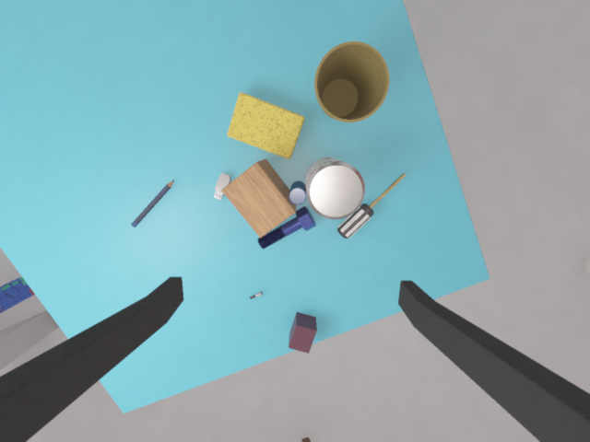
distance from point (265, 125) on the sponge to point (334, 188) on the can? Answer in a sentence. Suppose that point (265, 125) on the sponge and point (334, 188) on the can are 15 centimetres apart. That's given as 15 centimetres.
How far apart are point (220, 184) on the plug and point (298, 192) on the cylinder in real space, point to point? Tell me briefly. Straight line: 13.8 centimetres.
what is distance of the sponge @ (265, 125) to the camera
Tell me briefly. Depth: 40.2 centimetres.
